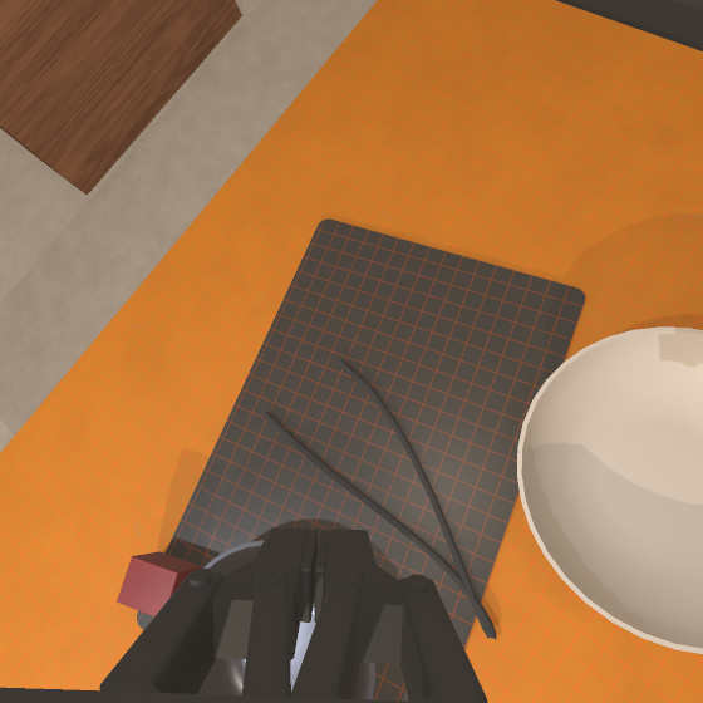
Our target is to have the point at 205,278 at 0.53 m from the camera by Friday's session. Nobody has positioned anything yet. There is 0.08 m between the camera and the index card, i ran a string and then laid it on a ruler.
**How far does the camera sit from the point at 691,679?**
Somewhere near 0.32 m.

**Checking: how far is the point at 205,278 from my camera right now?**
Around 0.48 m.

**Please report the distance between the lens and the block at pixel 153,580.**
I'd estimate 0.37 m.

